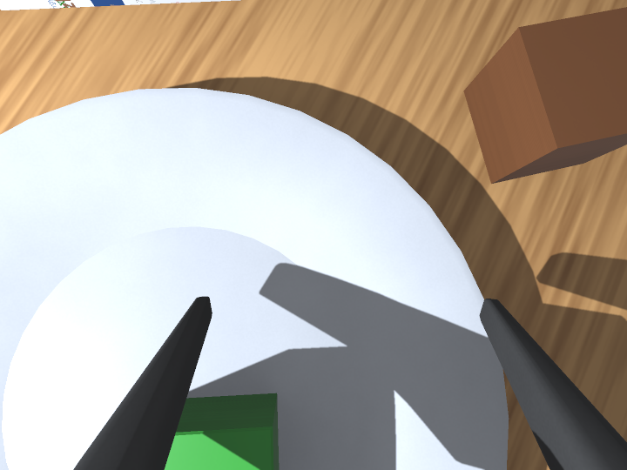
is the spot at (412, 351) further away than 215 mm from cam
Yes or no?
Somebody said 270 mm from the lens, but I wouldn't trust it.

No

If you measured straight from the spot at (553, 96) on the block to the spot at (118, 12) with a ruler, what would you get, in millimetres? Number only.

174

